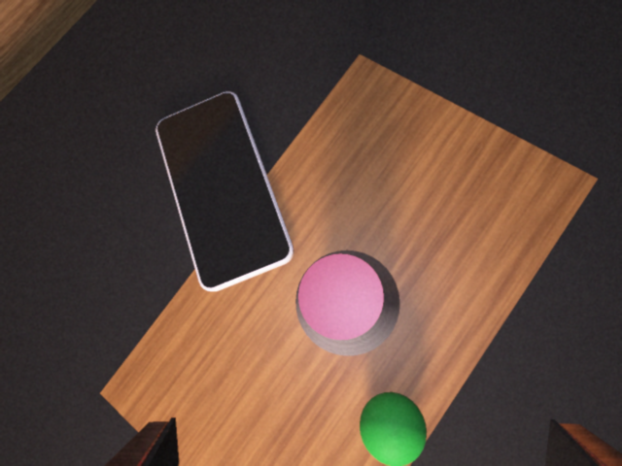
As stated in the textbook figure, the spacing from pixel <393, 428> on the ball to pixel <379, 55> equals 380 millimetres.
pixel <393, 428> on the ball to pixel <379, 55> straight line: 380 millimetres
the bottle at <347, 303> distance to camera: 178 millimetres
